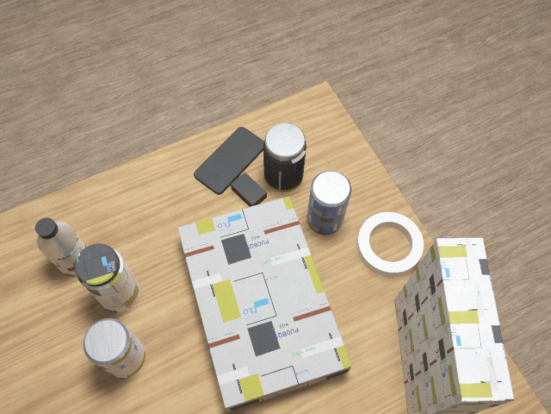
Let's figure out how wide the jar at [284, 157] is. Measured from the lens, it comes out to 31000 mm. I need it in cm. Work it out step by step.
31000 mm can't be right, so I'll go by the picture.
Depth: about 95.2 cm
Edge pixels: (263, 157), (305, 157)
Span in pixels = 305 - 263 = 42 px
Focal length: about 570 px
True span = depth * span in pixels / focal length = 95.2 * 42 / 570 = 7.0 cm
